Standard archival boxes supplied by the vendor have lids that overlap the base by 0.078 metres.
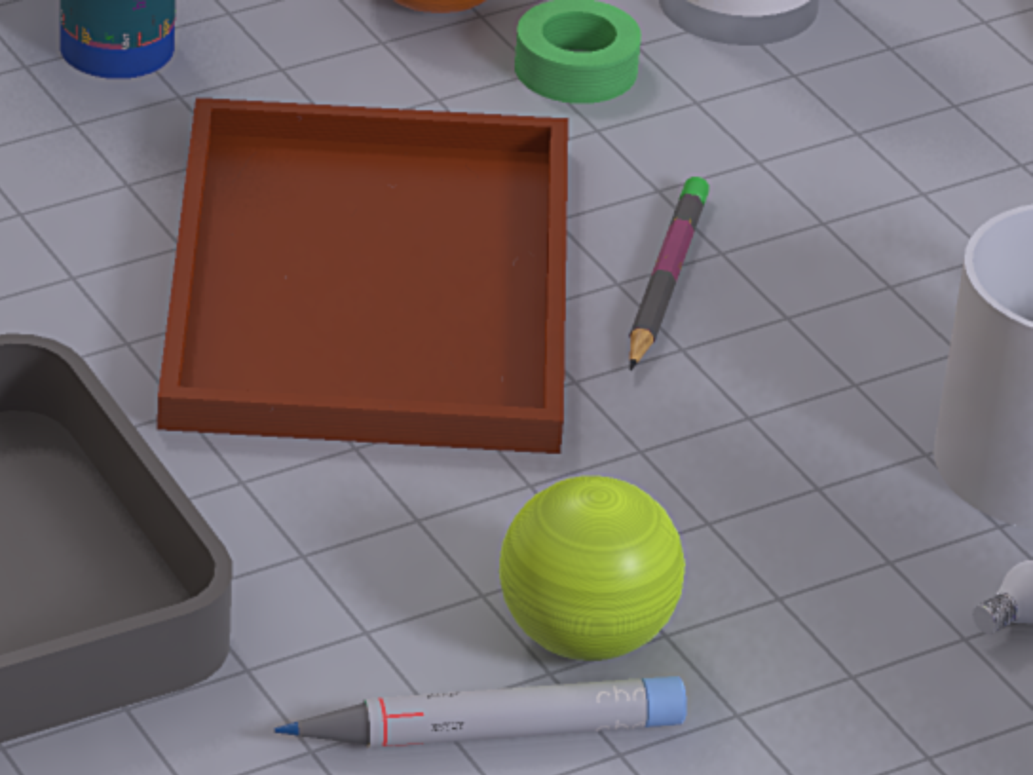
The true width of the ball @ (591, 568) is 0.07 metres.
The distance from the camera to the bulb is 1.66 metres.
